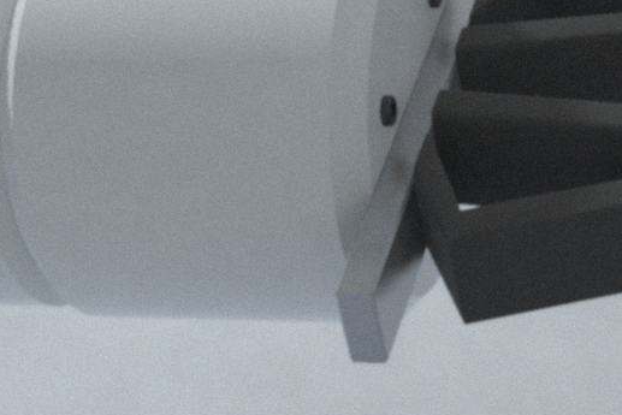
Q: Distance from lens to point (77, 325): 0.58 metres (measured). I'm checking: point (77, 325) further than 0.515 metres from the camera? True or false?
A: true
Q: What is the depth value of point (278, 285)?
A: 0.331 metres
